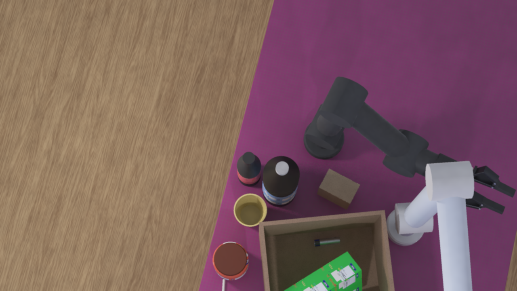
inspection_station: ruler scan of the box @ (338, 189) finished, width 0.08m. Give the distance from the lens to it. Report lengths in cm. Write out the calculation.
Actual size = 8.0 cm (as stated)
Edge pixels: (322, 181), (353, 197)
Apparent size = √((353 - 322)² + (197 - 181)²) = 35 px
Focal length ≈ 1060 px
Distance = focal length × actual size / apparent size = 1060 × 8.0 / 35 = 242.3 cm
